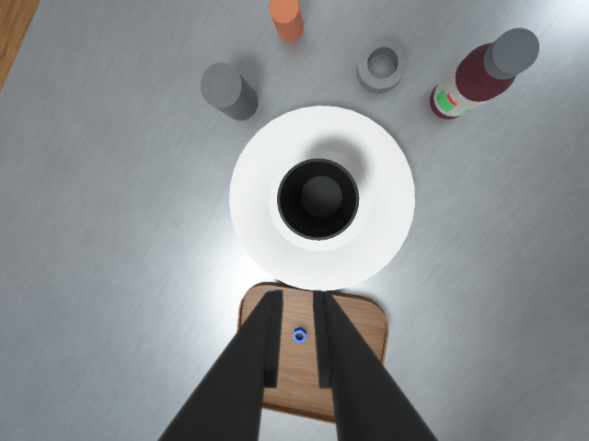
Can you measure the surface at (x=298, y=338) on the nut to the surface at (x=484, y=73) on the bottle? 339 mm.
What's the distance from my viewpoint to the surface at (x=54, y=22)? 380 mm.
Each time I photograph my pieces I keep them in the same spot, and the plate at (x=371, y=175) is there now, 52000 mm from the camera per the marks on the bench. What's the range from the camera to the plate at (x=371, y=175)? 52000 mm can't be right. It looks like about 341 mm.
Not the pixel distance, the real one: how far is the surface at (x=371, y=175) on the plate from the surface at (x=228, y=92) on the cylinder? 180 mm.
